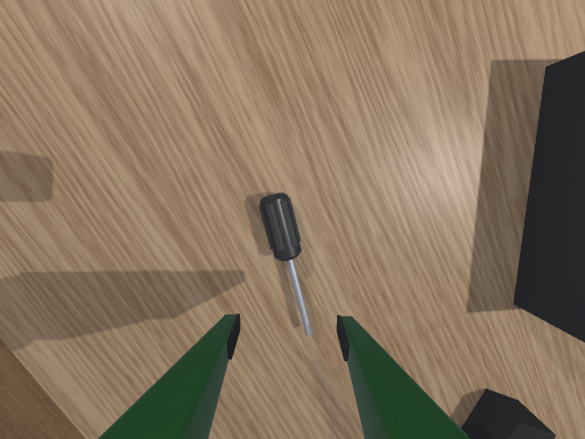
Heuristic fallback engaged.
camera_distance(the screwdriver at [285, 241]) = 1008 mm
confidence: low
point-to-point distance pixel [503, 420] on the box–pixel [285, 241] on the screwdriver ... 255 mm
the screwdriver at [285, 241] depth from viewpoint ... 174 mm
